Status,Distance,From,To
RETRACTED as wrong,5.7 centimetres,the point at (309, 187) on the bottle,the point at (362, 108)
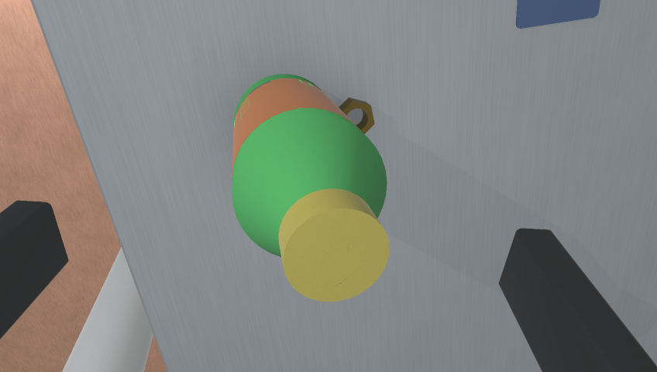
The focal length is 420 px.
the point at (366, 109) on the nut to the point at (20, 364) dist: 138.2 centimetres
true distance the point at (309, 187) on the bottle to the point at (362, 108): 12.2 centimetres
